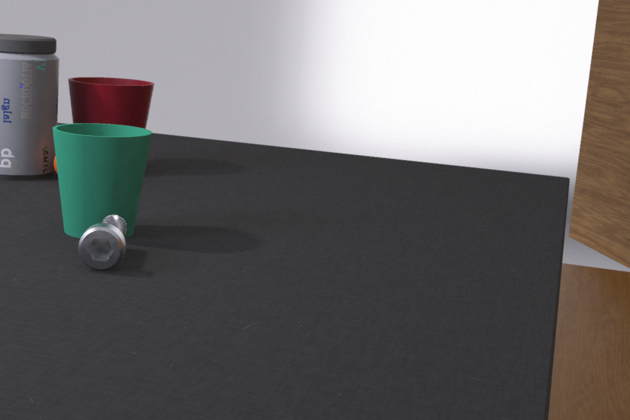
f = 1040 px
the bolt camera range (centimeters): 71.1
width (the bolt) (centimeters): 3.1
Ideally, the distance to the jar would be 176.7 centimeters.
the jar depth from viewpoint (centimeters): 99.7
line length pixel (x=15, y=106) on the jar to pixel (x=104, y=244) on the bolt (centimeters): 33.3
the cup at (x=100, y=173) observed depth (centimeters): 77.9
